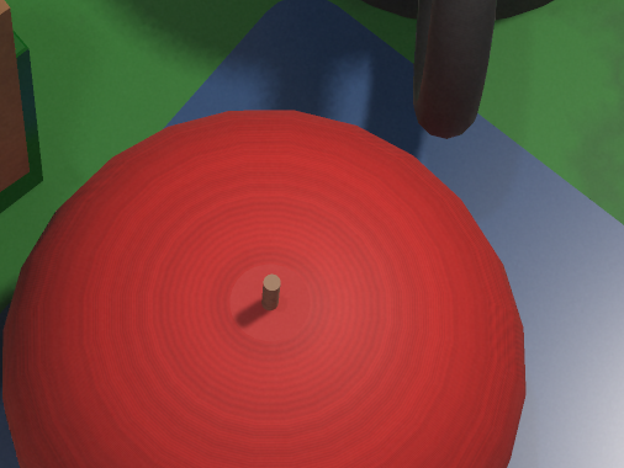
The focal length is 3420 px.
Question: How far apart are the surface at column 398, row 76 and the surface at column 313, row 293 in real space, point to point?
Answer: ~10 centimeters

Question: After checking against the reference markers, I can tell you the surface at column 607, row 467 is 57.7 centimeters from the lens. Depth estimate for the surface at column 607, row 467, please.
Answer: 57.7 centimeters

